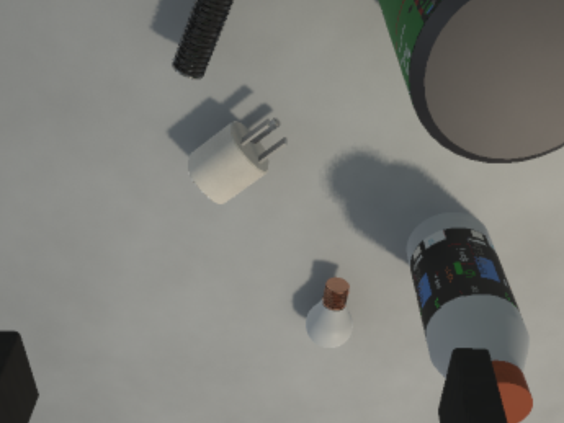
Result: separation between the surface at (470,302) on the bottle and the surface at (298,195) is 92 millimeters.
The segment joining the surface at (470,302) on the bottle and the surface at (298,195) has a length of 92 millimeters.
